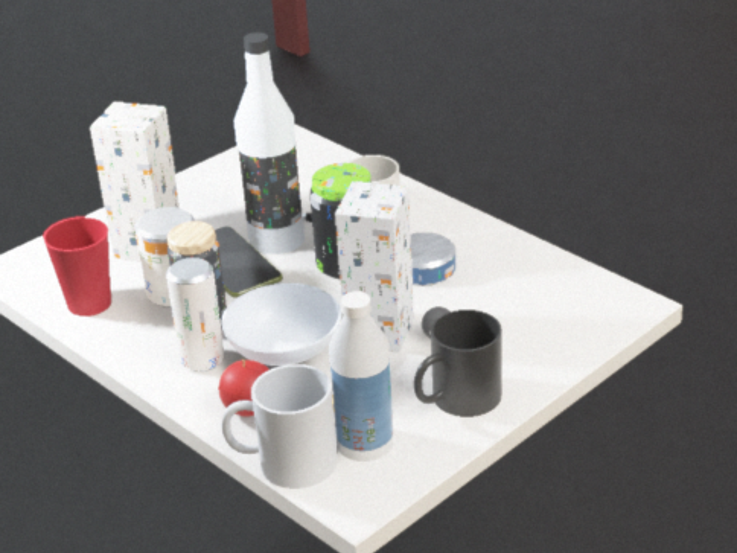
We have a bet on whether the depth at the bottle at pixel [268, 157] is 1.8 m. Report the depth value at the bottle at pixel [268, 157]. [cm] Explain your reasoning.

Physical size ≈ 7.2 cm
Opposite edges: (239, 146), (295, 140)
Size in pixels = √((295 − 239)² + (146 − 140)²) = 56 px
Focal length ≈ 1410 px
Distance from the camera = focal length × physical size / size in pixels = 1410 × 7.2 / 56 = 181.3 cm
